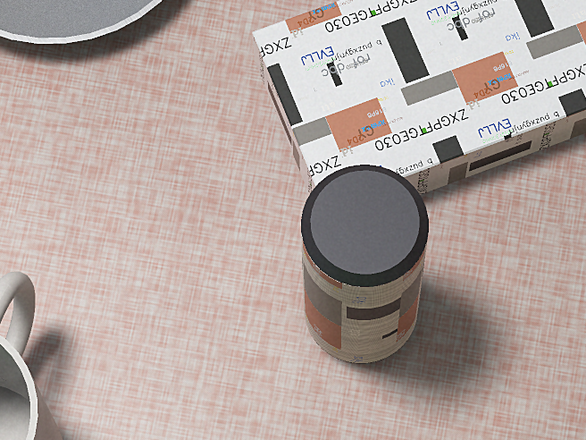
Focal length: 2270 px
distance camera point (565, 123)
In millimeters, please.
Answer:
Approximately 1063 mm.
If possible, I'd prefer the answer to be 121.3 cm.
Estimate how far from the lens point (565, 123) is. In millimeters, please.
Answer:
Approximately 1063 mm.
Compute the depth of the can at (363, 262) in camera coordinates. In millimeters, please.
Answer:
Approximately 930 mm.
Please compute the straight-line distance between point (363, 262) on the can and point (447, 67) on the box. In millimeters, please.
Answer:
Approximately 164 mm.
